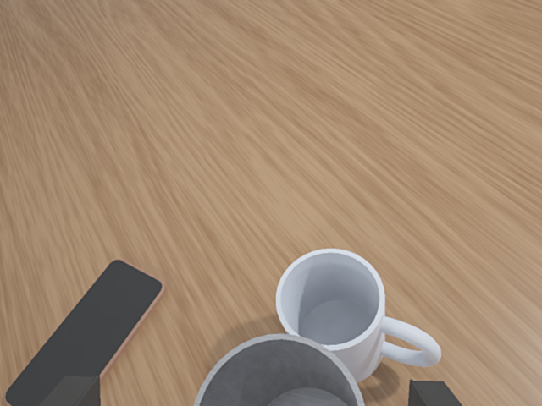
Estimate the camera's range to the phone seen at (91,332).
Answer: 37 cm.
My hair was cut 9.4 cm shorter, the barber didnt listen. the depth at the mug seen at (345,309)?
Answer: 33.9 cm.
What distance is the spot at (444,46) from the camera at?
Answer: 50.5 cm.
